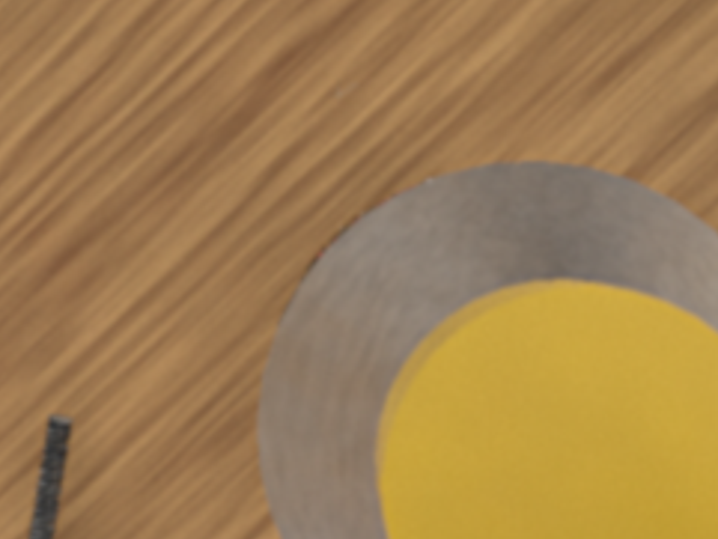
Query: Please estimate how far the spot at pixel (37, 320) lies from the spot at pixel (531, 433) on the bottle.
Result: 11.9 centimeters.
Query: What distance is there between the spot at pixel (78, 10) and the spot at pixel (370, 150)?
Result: 4.6 centimeters.
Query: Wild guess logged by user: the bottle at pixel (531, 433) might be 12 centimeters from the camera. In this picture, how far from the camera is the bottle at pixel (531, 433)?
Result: 11.5 centimeters.
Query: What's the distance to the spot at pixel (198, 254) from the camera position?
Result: 21.9 centimeters.
